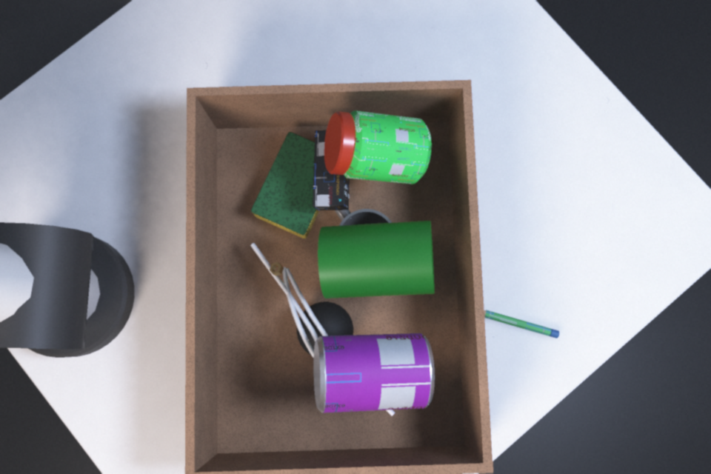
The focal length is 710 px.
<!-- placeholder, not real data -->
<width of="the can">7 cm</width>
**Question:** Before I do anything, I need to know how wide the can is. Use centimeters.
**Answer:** 7.1 cm.

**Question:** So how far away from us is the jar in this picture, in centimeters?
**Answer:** 69.9 cm.

